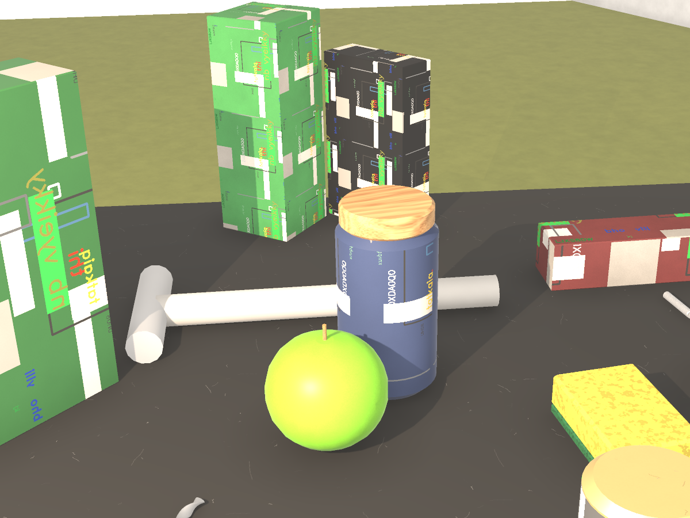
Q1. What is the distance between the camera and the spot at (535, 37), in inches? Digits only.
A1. 172.8

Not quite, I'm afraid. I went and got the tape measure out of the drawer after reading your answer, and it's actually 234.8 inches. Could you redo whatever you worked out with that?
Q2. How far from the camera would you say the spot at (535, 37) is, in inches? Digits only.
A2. 234.8

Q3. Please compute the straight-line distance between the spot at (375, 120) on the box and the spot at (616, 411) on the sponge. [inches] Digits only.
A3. 20.3

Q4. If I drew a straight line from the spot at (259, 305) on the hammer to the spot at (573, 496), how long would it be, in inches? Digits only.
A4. 15.4

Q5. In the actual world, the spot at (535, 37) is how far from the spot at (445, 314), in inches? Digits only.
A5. 203.5

